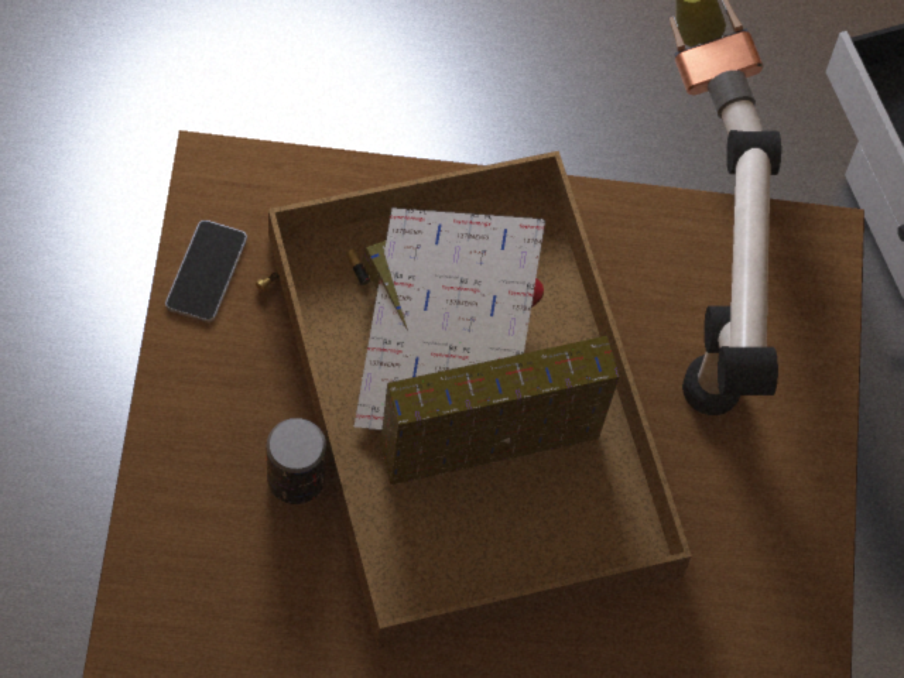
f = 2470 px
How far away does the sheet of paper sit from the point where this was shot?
3.19 meters
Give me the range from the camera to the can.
3.06 meters
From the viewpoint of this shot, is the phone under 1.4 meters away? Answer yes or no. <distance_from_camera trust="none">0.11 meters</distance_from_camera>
No
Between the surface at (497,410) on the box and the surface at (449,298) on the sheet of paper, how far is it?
0.23 meters
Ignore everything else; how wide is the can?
0.07 meters
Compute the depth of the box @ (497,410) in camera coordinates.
3.02 meters
